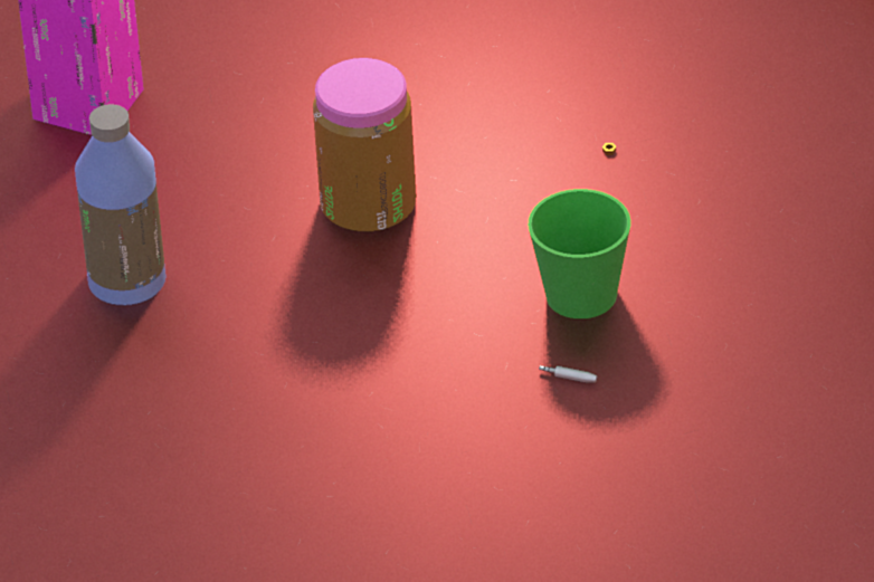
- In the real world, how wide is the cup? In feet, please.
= 0.2
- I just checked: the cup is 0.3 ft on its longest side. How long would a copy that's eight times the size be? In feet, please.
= 2.4
